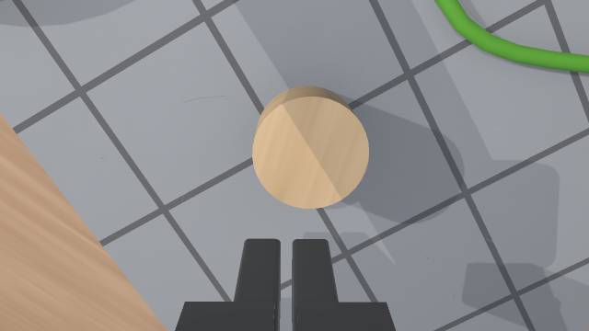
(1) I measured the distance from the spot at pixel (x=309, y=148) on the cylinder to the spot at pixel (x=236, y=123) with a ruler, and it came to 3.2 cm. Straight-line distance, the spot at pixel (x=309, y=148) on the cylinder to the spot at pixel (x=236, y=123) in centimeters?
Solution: I get 3.2 cm.
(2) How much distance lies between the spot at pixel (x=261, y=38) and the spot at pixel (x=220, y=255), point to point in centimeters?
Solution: Straight line: 7.9 cm.
